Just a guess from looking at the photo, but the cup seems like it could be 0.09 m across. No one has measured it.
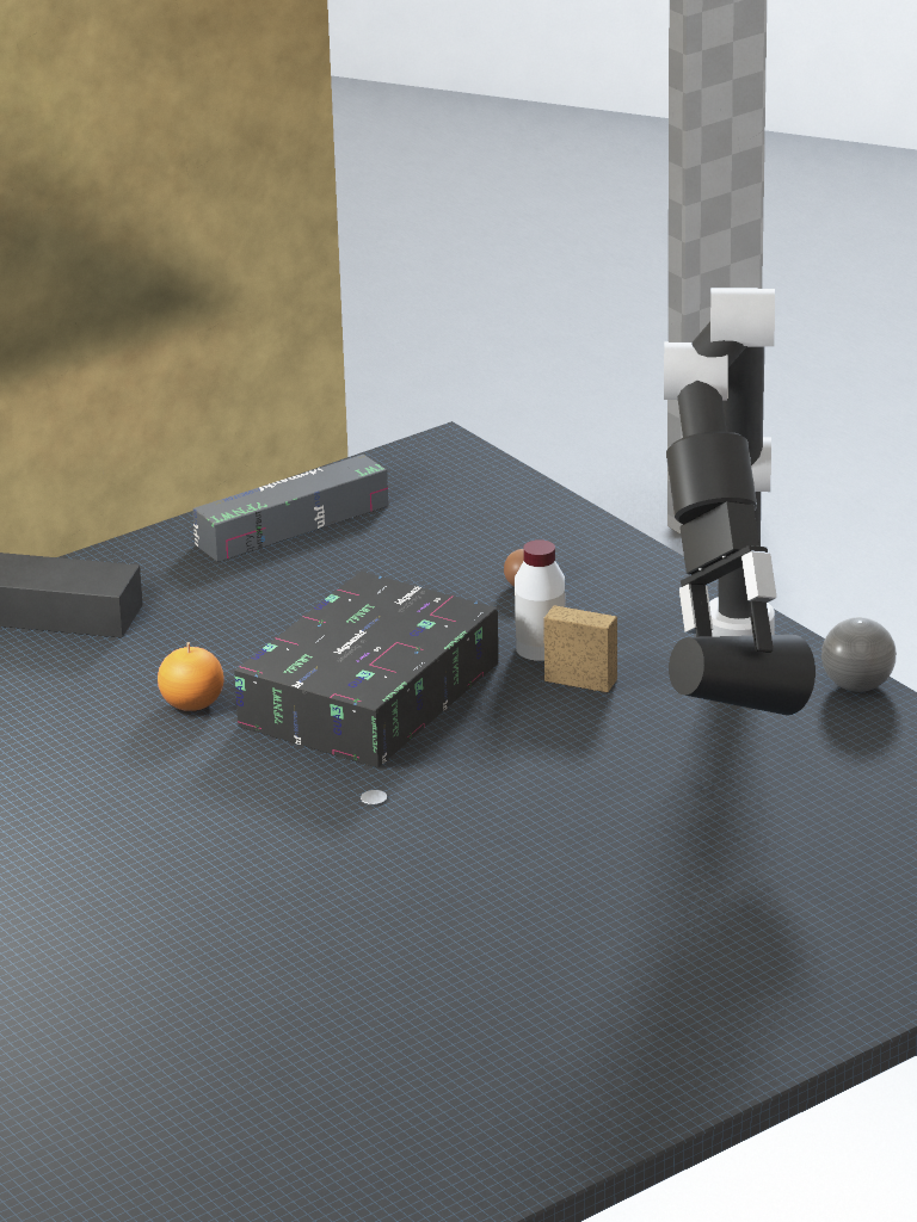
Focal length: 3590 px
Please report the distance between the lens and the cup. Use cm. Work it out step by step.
Real span ~ 6.0 cm
Edge pixels: (742, 636), (742, 705)
Span in pixels = 705 - 636 = 69 px
Depth = focal length * real span / span in pixels = 3590 * 6.0 / 69 = 312.2 cm
